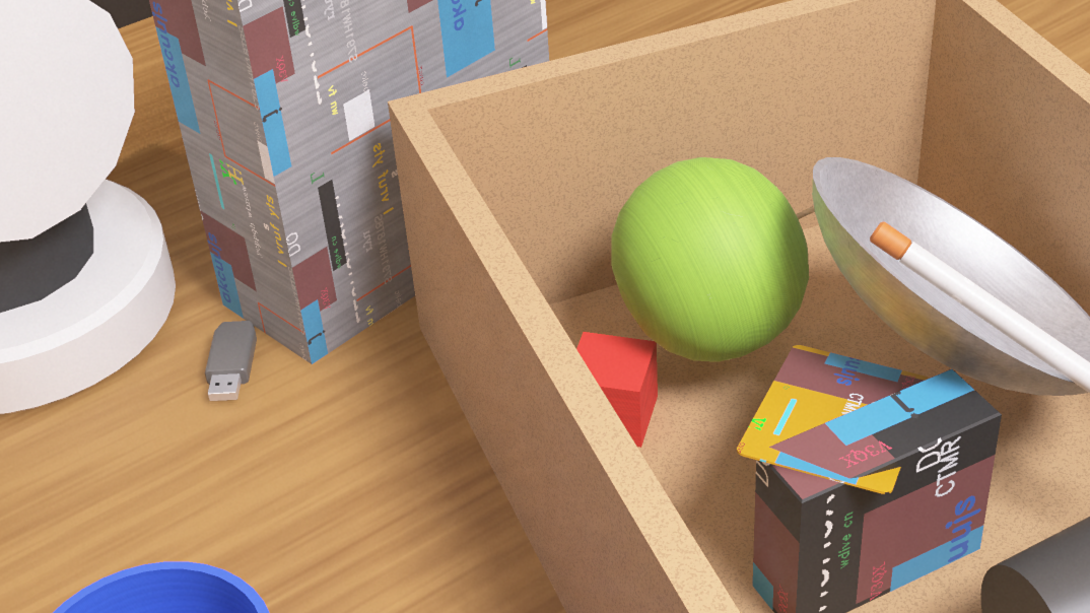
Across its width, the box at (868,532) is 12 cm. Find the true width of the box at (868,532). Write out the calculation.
True size ≈ 12.0 cm (your figure)
So the width is 12.0 cm.
